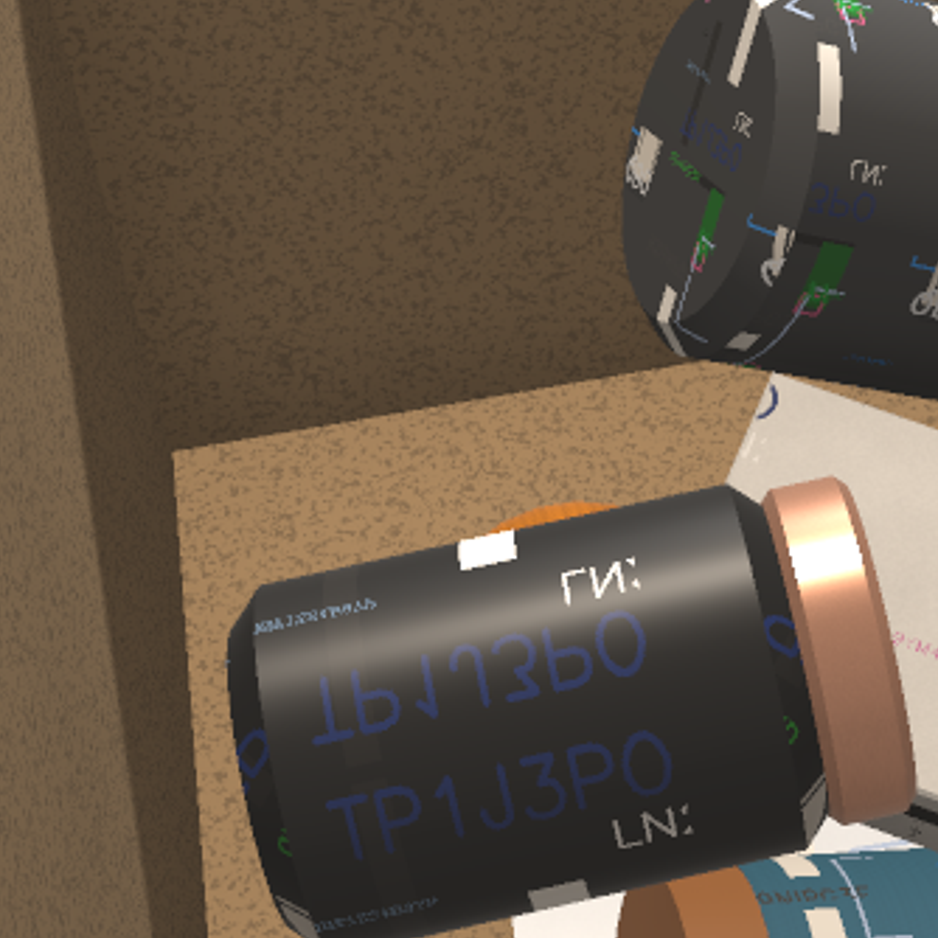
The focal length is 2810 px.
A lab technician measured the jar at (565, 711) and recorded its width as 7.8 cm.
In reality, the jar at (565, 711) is 7.8 cm wide.
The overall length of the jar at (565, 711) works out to 13.4 cm.
